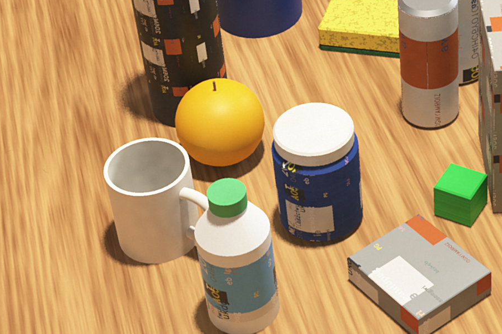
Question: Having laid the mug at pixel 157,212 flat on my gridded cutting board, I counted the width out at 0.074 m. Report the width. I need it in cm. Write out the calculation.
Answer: Real size = 7.4 cm (from the question)
No estimate is needed, so the answer is 7.4 cm.
